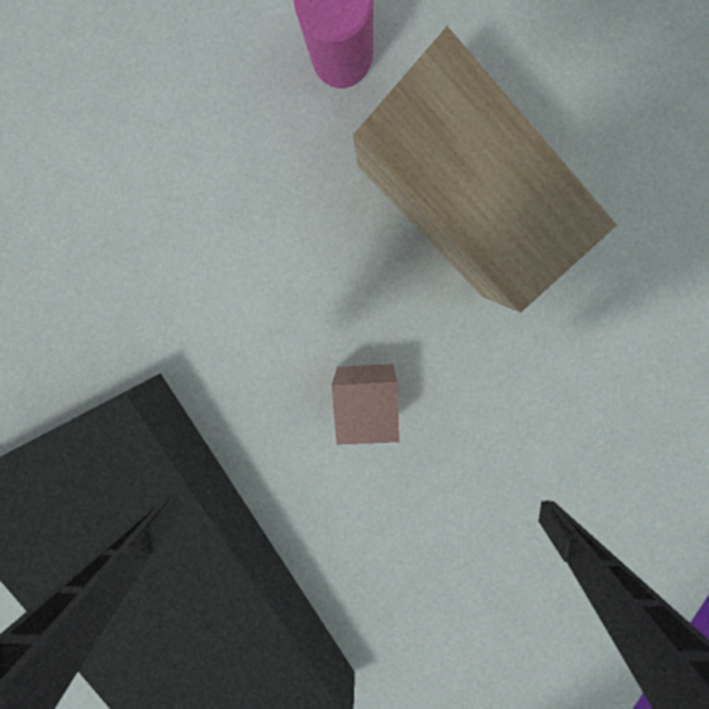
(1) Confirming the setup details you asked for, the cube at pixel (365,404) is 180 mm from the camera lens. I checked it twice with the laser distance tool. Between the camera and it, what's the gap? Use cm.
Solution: It's 18 cm.
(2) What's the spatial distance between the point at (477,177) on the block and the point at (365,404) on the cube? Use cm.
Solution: Straight line: 10.2 cm.
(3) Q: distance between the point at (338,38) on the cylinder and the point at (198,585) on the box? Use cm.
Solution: I get 25.2 cm.
